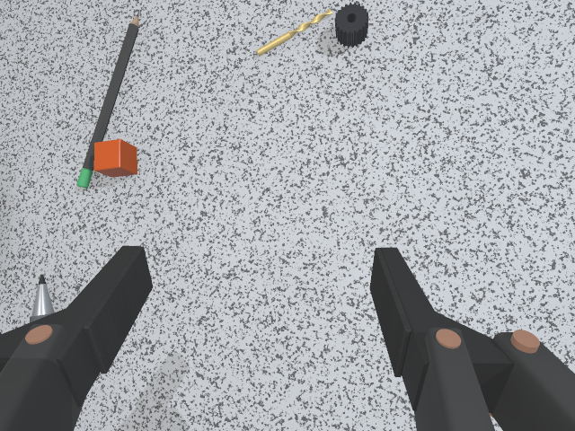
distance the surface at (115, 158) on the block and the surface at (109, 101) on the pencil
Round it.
6cm.
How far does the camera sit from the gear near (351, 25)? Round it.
24cm.
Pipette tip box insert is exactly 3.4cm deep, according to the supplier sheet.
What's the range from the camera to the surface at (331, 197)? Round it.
24cm.
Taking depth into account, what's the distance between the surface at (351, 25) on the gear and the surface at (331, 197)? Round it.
12cm.
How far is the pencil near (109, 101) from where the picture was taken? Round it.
28cm.
